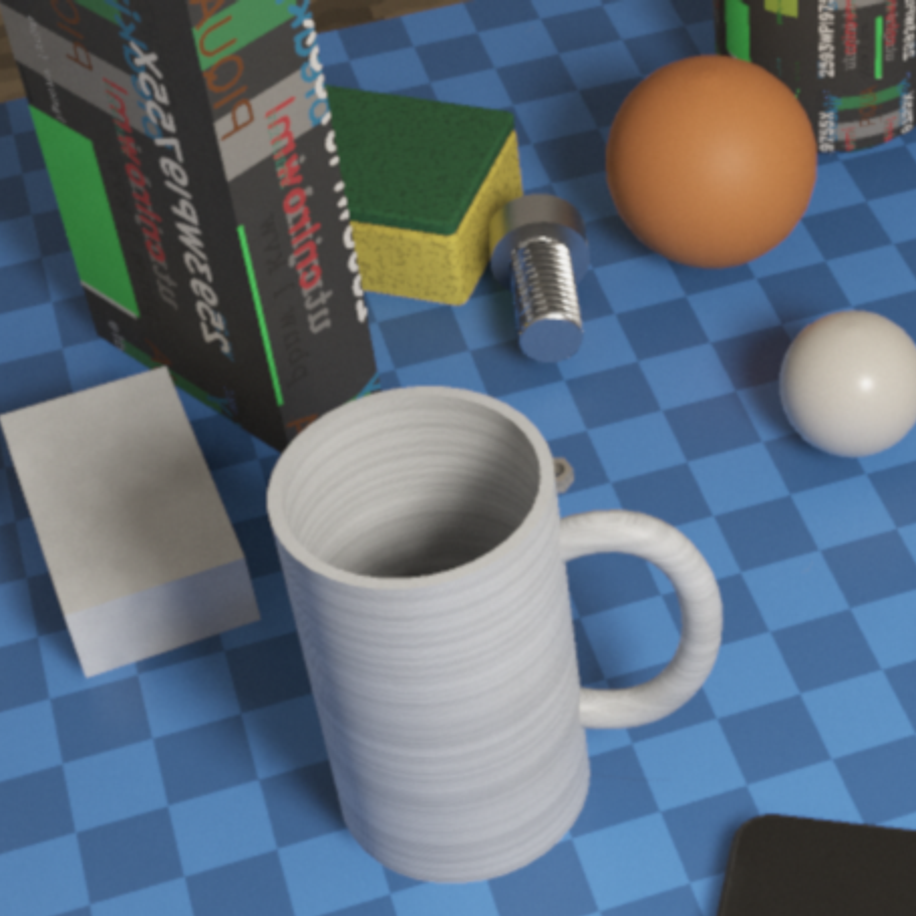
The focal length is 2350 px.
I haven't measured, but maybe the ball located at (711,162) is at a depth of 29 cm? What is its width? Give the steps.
Distance from the camera ≈ 72.7 cm
Edge pixels: (637, 87), (786, 237)
Size in the image = √((786 − 637)² + (237 − 87)²) = 211 px
True size = distance from the camera × size in the image / focal length = 72.7 × 211 / 2350 = 6.5 cm
